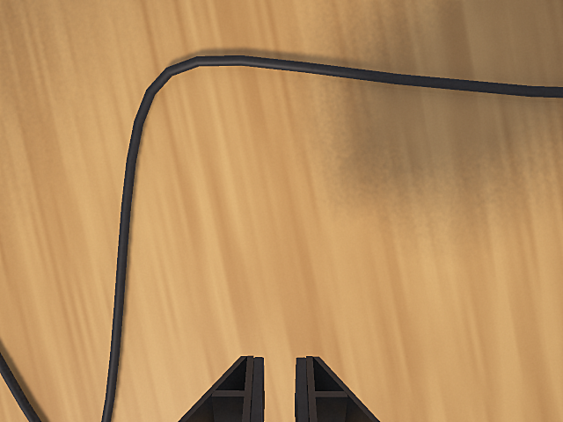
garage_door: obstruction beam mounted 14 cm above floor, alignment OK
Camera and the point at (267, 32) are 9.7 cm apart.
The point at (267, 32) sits 9.7 cm from the camera.
